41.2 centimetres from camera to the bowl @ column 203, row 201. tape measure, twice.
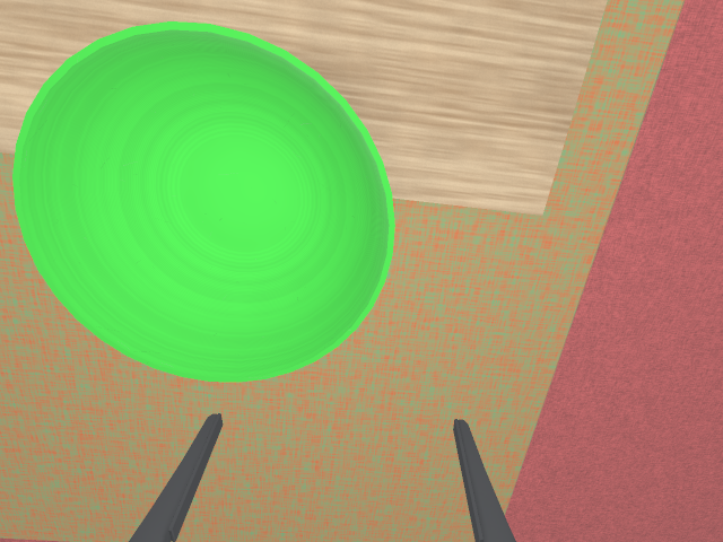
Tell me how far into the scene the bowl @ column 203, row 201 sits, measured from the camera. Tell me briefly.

Along the camera's viewing axis, the bowl @ column 203, row 201 is 41.2 centimetres out.

